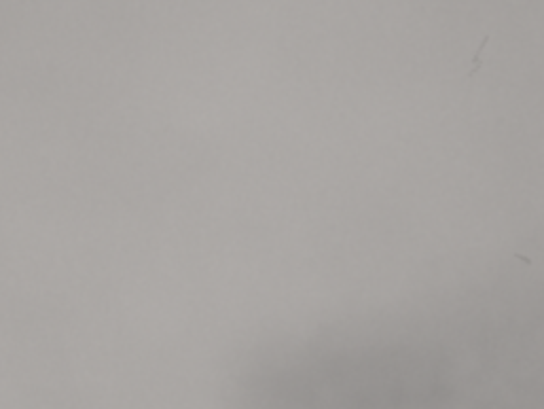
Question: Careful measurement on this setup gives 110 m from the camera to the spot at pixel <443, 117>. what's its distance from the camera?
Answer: 110 m can't be right. It looks like about 110 millimetres.

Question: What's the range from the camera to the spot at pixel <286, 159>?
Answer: Roughly 116 millimetres

